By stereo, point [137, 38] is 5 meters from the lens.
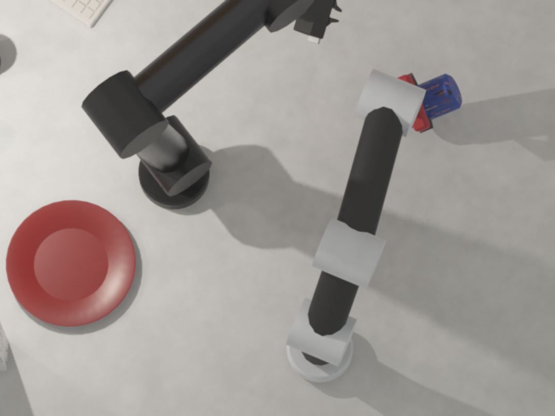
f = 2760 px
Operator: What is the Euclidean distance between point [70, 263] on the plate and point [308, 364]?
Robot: 0.46 meters.
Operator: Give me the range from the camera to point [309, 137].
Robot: 4.96 meters.
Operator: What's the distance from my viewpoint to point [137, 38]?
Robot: 5 meters.
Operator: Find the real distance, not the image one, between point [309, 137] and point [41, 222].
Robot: 0.5 meters.
